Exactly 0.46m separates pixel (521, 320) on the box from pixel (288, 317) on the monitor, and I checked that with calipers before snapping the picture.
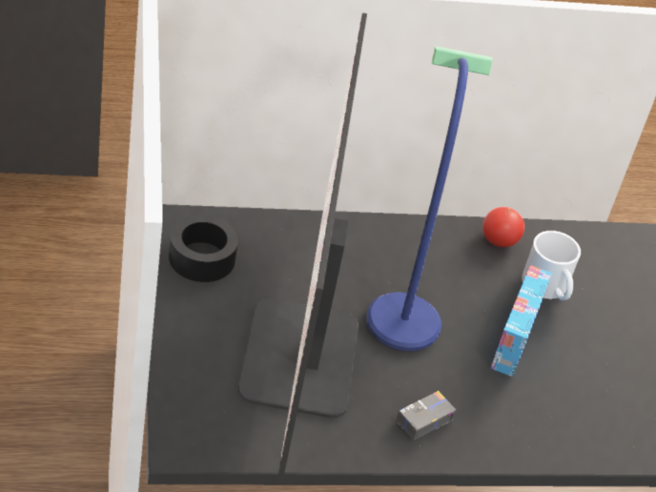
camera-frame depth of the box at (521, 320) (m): 2.68
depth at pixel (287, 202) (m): 3.56
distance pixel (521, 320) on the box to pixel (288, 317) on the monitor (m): 0.46
